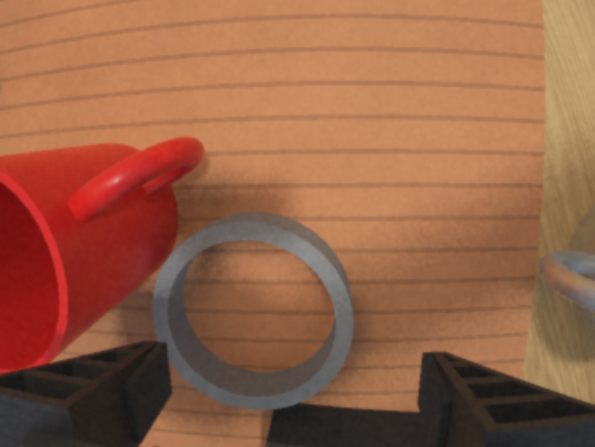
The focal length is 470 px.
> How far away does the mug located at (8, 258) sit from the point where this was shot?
The distance from the camera to the mug located at (8, 258) is 18.1 cm.
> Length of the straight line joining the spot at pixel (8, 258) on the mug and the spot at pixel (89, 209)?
The segment joining the spot at pixel (8, 258) on the mug and the spot at pixel (89, 209) has a length of 8.4 cm.
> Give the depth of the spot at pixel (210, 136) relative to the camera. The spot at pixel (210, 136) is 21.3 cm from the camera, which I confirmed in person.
Seen from the camera, the spot at pixel (210, 136) lies at a depth of 21.3 cm.
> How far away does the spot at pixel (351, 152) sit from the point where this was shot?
In camera coordinates, the spot at pixel (351, 152) has a depth of 20.9 cm.
